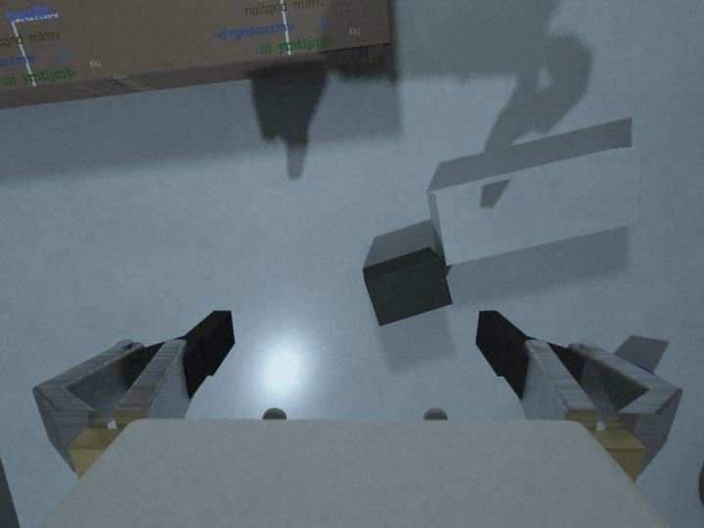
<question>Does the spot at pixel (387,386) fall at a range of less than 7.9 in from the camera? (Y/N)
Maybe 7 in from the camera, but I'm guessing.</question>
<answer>N</answer>
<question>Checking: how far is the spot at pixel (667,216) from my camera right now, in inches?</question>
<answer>8.1</answer>
